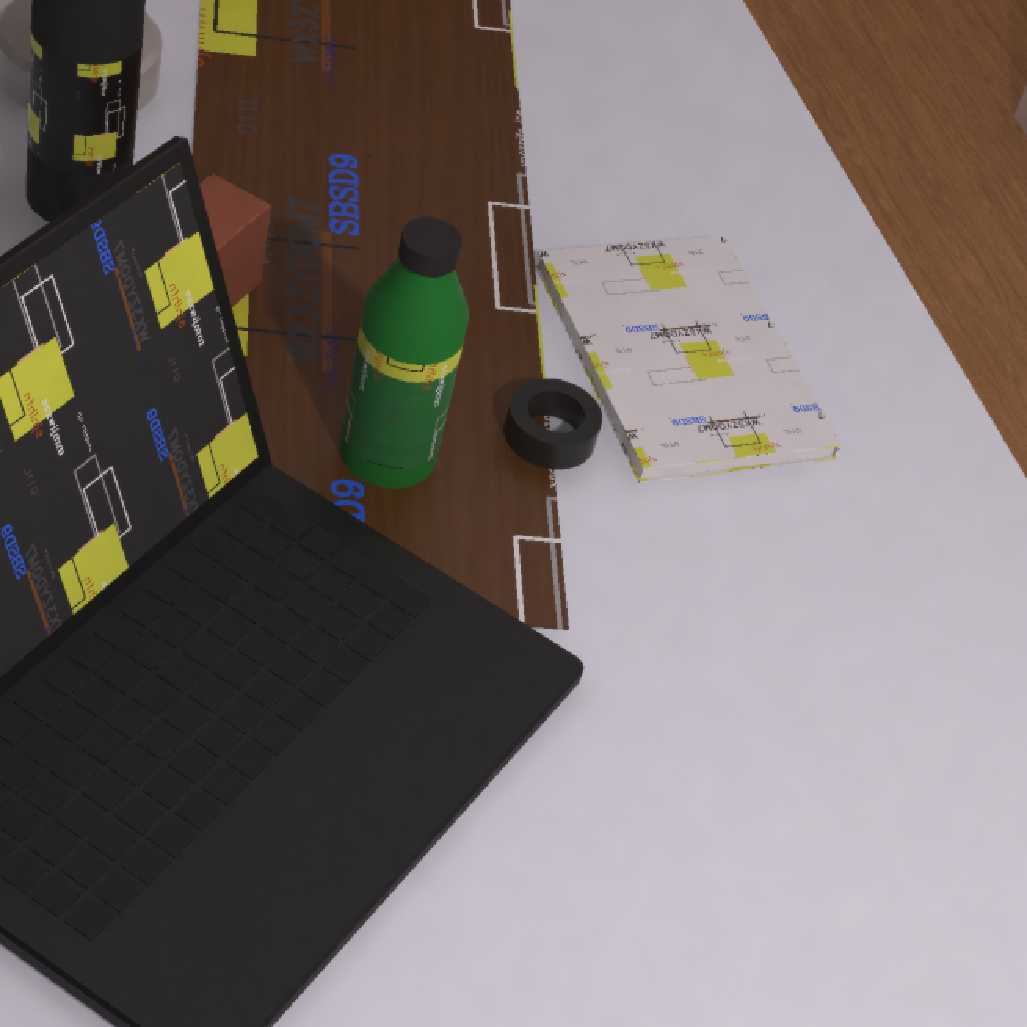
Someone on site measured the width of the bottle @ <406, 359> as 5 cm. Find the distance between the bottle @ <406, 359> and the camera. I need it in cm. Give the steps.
Actual size = 5.0 cm (as stated)
Edge pixels: (358, 342), (458, 362)
Size in pixels = √((458 - 358)² + (362 - 342)²) = 102 px
Focal length ≈ 2290 px
Distance from the camera = focal length × actual size / size in pixels = 2290 × 5.0 / 102 = 112.3 cm
